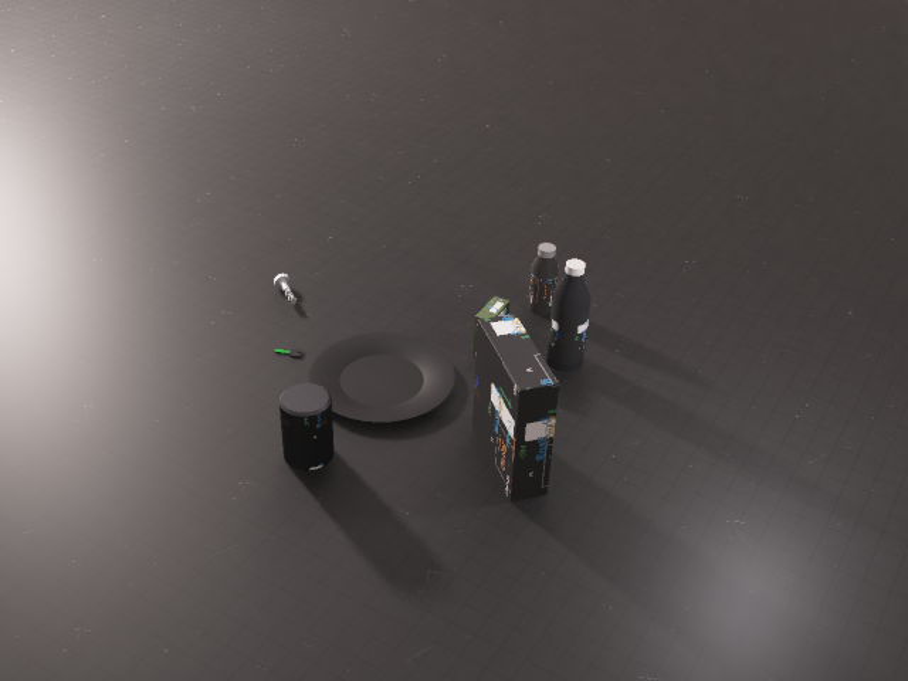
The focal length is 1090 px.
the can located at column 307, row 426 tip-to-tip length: 0.4 ft
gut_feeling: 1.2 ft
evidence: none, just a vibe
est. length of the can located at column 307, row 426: 0.4 ft
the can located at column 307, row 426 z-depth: 5 ft
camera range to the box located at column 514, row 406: 4.8 ft
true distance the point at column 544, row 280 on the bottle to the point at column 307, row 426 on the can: 1.8 ft
